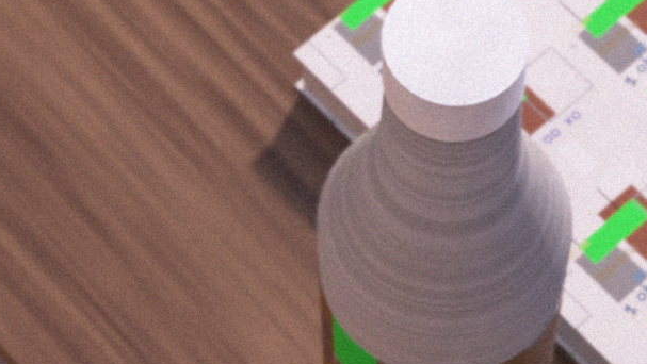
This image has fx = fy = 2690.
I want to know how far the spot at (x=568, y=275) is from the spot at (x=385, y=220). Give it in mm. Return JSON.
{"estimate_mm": 163}

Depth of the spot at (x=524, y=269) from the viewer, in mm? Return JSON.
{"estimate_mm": 609}

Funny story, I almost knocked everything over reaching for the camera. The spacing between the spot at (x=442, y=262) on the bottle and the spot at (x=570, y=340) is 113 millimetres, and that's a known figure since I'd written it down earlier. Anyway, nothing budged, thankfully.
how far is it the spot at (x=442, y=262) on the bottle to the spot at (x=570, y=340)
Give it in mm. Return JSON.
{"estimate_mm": 113}

